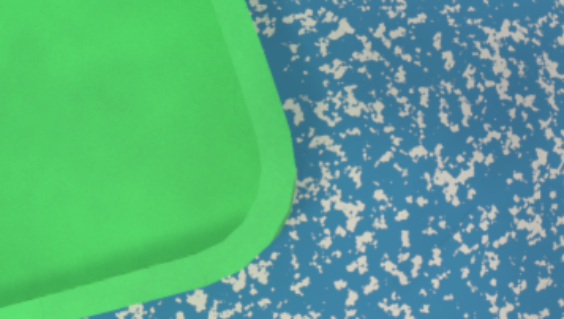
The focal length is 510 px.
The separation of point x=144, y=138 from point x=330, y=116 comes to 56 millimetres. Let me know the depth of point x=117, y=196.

148 millimetres

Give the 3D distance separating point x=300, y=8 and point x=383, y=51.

28 millimetres

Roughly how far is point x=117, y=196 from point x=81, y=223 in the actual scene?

15 millimetres

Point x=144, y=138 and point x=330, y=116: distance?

56 millimetres

